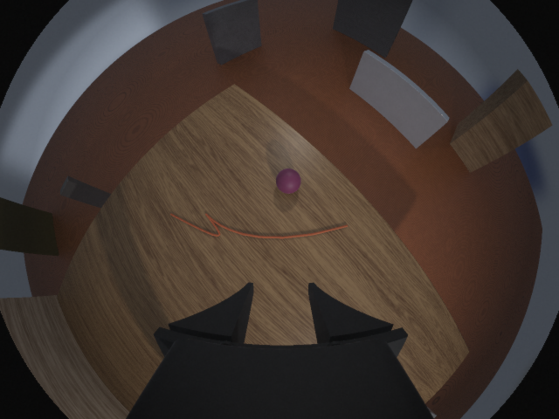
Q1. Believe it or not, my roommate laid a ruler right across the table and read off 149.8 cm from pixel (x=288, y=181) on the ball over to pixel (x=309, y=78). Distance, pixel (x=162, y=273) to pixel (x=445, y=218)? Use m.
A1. about 1.721 m

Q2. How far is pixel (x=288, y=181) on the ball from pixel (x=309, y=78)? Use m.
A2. 1.498 m

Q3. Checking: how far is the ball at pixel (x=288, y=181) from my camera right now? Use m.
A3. about 0.289 m

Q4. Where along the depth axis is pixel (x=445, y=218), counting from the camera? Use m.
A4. about 1.046 m

